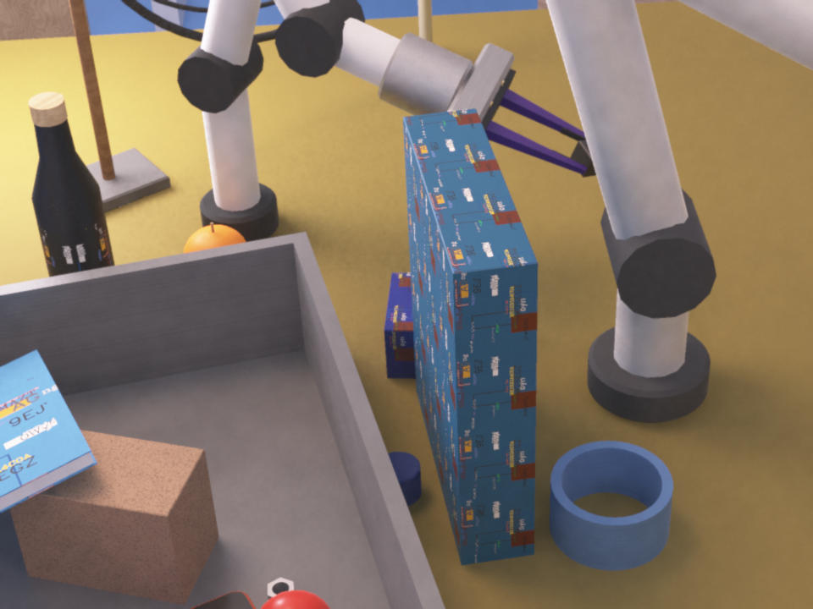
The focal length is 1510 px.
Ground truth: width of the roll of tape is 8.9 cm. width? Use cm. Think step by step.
Real size = 8.9 cm (given)
Answer: 8.9 cm
